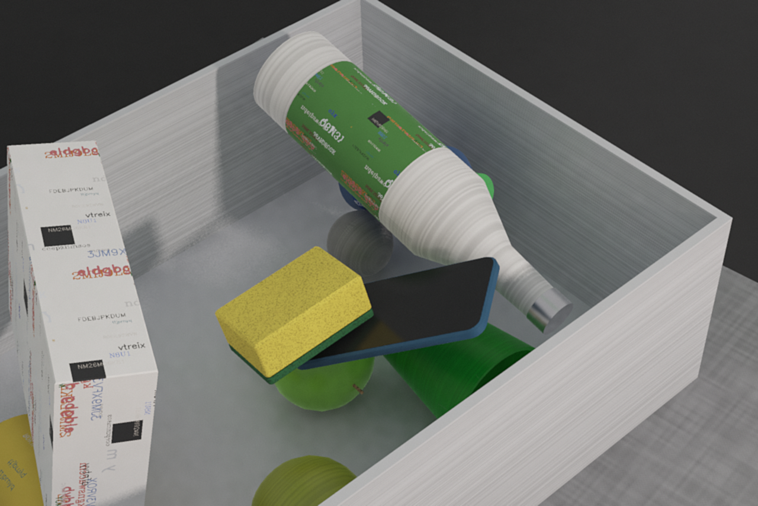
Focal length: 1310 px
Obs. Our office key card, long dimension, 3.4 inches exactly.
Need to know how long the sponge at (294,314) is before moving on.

Approx. 4 inches

